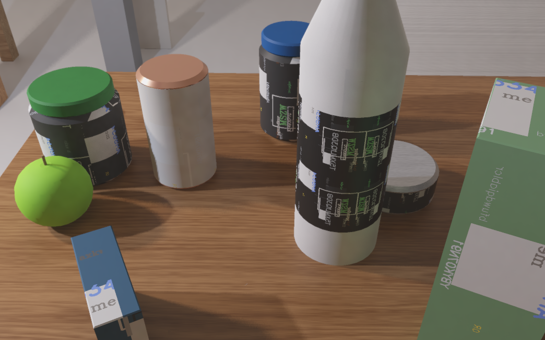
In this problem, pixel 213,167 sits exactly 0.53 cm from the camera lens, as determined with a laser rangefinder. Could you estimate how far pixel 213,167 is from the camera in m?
About 0.53 m, going by the photo. Is 0.53 cm a typo?
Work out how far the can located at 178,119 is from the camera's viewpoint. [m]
0.467 m
